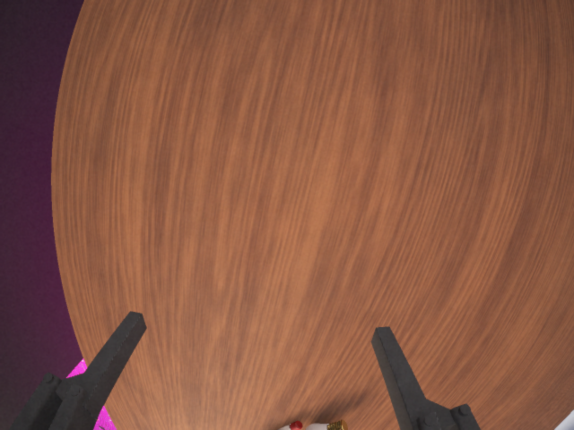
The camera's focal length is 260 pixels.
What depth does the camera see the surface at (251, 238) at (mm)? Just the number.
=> 142
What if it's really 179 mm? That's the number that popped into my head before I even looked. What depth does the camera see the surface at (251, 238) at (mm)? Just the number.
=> 142
